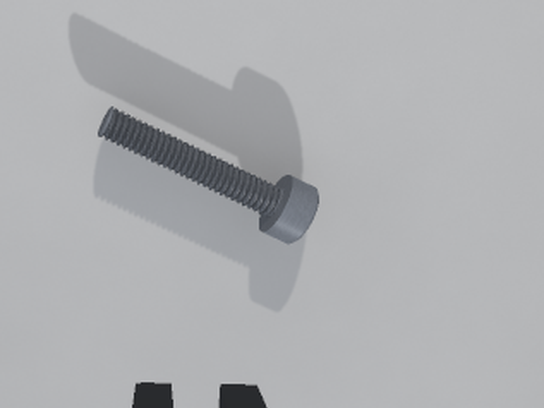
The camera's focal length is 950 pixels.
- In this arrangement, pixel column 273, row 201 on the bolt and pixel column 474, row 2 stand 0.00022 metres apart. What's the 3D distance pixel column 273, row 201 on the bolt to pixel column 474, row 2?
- 0.00022 metres can't be right. It looks like about 0.063 metres.
